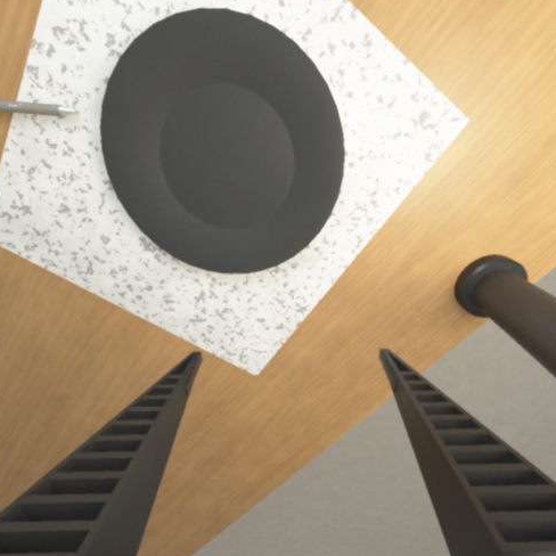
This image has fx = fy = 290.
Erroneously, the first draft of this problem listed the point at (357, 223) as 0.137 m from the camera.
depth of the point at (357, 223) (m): 0.374
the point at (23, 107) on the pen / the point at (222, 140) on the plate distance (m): 0.206
